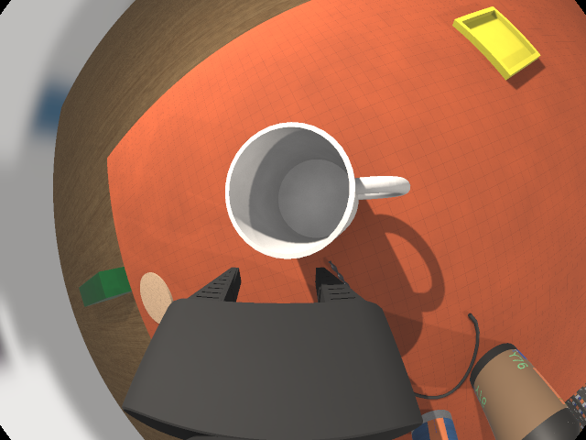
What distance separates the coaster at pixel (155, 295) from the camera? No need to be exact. 28 cm
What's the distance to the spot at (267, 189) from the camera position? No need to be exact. 19 cm
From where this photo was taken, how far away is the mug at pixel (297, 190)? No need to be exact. 21 cm
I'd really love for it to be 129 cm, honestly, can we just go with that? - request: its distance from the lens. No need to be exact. 21 cm
